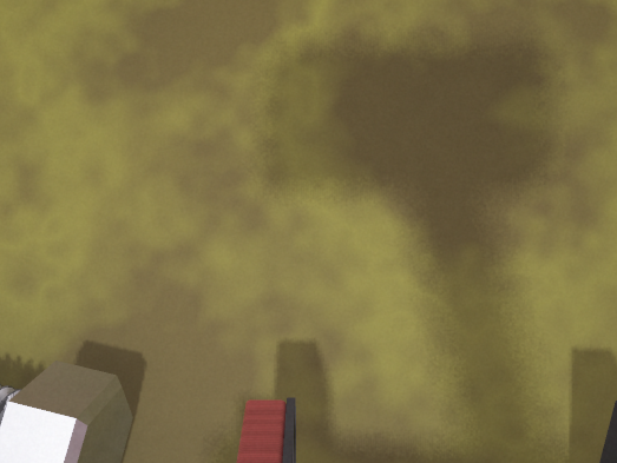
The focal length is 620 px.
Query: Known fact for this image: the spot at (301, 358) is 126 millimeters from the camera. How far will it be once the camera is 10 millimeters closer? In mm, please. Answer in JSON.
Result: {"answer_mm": 116}
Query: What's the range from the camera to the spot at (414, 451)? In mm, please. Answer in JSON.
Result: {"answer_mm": 120}
